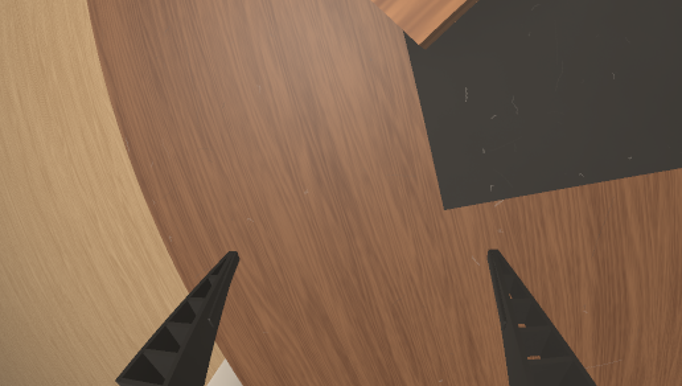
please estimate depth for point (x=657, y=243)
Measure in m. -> 0.216 m.
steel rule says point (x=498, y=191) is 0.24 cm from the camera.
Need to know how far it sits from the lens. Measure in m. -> I think there's been a mix-up: it looks like 0.238 m, not 0.24 cm.
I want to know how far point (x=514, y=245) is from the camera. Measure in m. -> 0.246 m.
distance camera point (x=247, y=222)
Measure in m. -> 0.292 m.
